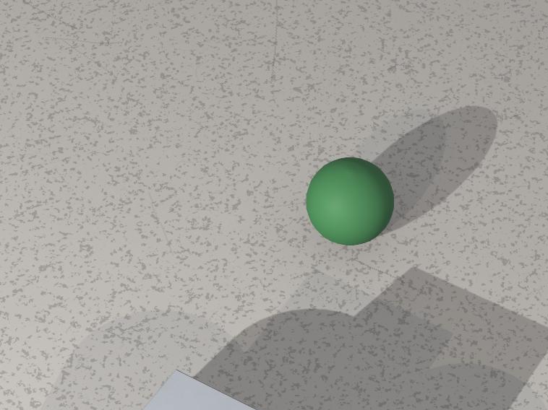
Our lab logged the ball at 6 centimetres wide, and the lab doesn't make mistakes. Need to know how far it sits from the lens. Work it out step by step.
Actual size: about 6.0 cm (your figure)
Edges: (306, 201), (393, 201)
Apparent size = 393 - 306 = 87 px
Focal length: about 1830 px
Distance from the camera = focal length * actual size / apparent size = 1830 * 6.0 / 87 = 126.2 cm
